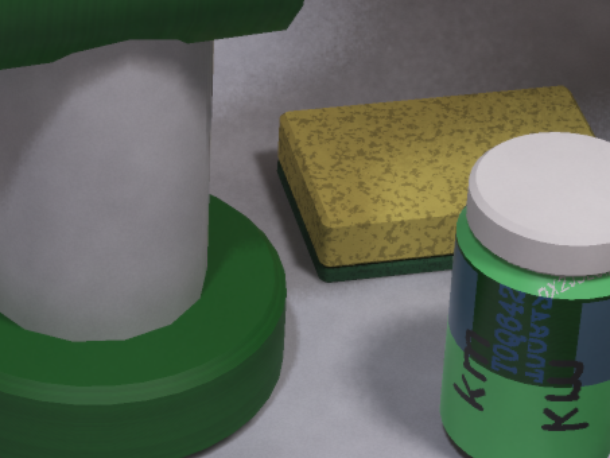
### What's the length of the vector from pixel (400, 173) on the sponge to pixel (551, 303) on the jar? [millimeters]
I get 149mm.

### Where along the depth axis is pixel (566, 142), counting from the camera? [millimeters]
Depth: 924mm.

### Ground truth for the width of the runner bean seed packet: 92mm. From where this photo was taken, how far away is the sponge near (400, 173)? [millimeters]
1031mm.

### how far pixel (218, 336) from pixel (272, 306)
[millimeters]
It comes to 24mm.

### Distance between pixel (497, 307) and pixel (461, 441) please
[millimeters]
Around 59mm.

